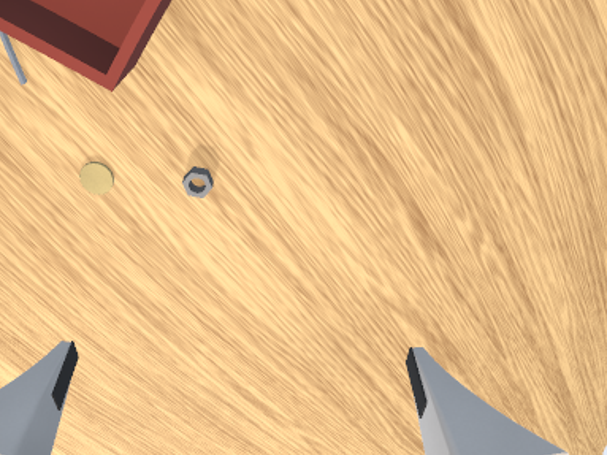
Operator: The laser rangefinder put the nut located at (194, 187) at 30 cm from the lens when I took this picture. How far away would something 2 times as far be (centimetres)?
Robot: 60
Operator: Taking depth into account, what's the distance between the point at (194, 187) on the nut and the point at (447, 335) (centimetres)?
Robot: 23
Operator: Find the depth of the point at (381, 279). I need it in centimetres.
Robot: 35
